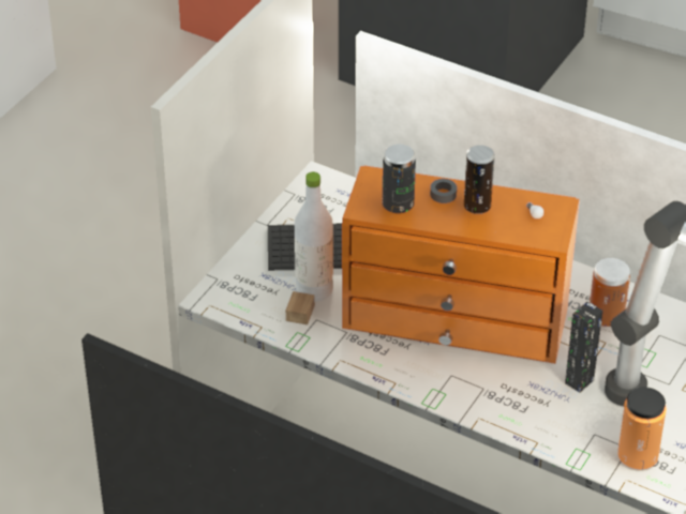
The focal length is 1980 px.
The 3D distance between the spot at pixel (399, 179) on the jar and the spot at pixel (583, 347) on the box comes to 0.47 m.
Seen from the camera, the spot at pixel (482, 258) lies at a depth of 3.72 m.
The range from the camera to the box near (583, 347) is 3.74 m.
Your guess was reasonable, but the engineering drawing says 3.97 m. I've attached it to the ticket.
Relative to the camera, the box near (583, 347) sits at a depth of 3.97 m.
